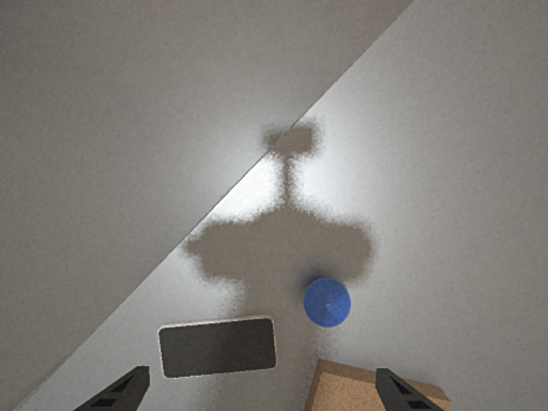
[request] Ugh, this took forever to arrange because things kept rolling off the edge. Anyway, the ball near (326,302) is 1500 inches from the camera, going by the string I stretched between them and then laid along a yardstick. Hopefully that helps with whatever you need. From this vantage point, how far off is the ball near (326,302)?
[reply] It looks closer to 14.1 inches, so I'd double-check that 1500 inches.
